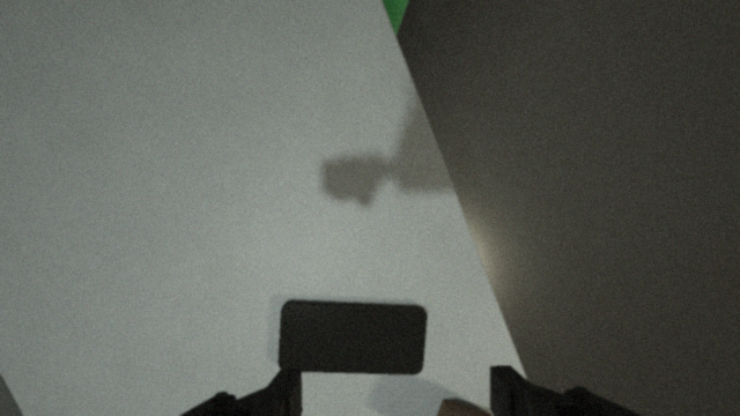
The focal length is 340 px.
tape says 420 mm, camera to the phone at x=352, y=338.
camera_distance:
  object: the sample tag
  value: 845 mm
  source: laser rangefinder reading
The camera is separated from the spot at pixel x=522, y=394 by 137 mm.
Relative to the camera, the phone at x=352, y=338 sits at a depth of 420 mm.
